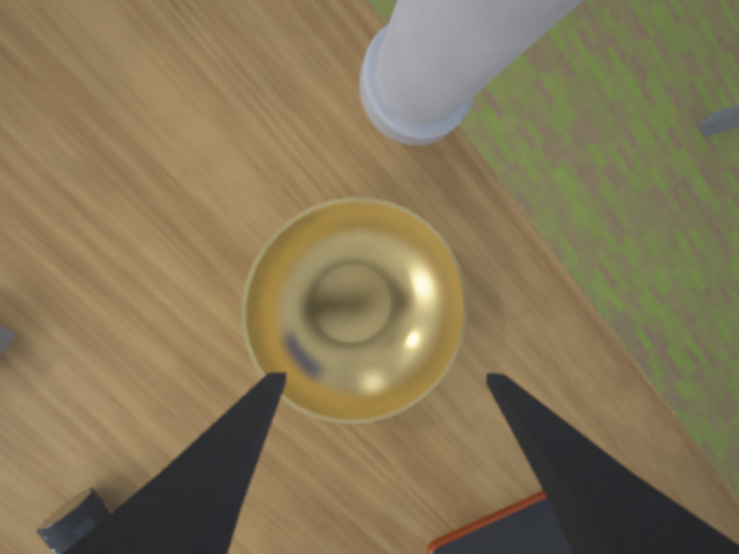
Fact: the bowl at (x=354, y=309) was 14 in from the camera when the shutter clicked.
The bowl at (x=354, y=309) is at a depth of 14 in.
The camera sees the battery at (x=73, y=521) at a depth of 11 in.
